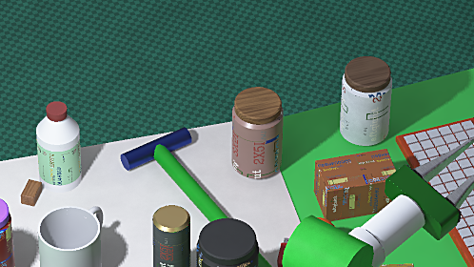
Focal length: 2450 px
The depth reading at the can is 3.44 m.
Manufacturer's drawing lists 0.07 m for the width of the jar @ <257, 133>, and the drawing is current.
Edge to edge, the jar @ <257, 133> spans 0.07 m.
